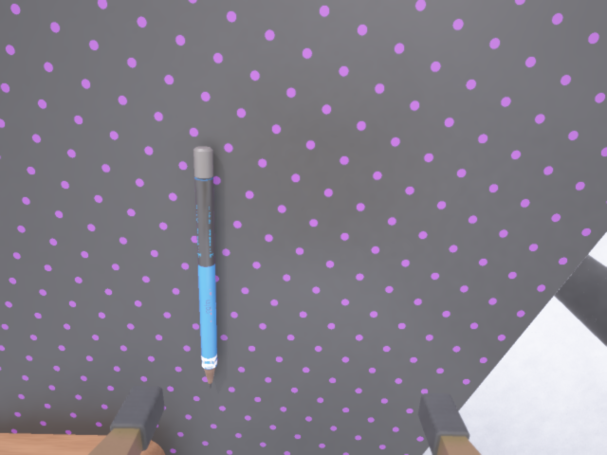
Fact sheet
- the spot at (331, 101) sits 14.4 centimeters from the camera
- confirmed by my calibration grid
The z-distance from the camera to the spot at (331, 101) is 14.4 centimeters.
